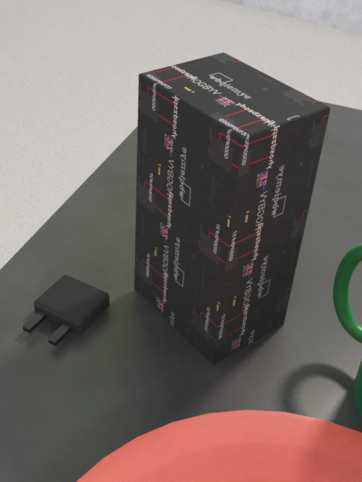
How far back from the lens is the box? Around 14.6 inches
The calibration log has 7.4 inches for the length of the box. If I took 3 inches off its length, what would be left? 4.4 inches
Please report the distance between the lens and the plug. Around 18 inches
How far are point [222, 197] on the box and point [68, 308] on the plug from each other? Around 6 inches
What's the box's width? Around 4.5 inches
